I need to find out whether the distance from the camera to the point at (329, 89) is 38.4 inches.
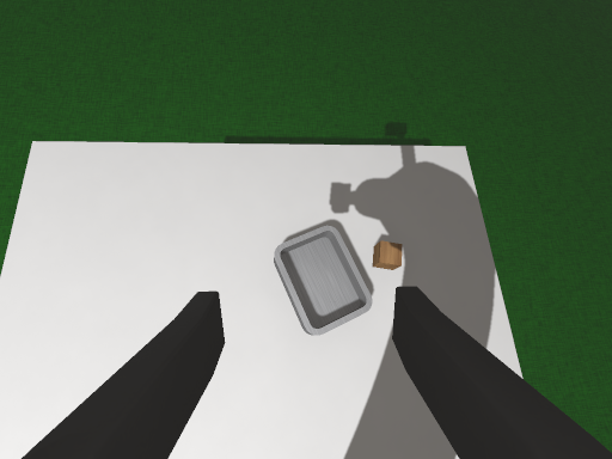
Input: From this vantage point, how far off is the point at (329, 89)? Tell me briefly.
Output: Looks like 55 inches.
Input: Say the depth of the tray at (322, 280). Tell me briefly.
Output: I'd say 15.1 inches.
